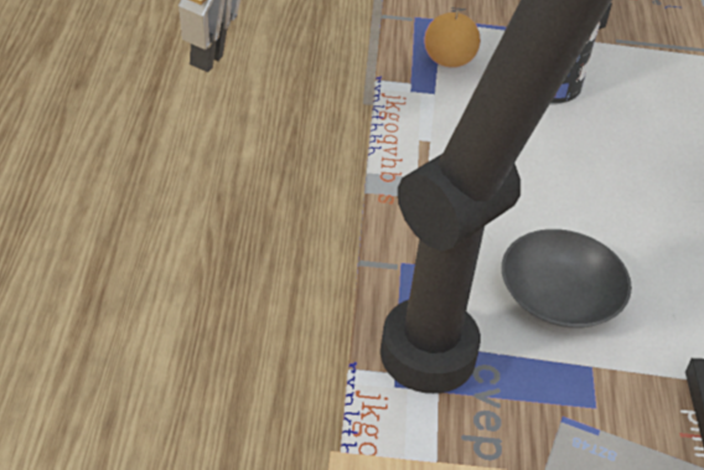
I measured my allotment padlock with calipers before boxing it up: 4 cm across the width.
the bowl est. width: 11.3 cm
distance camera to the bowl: 103.2 cm
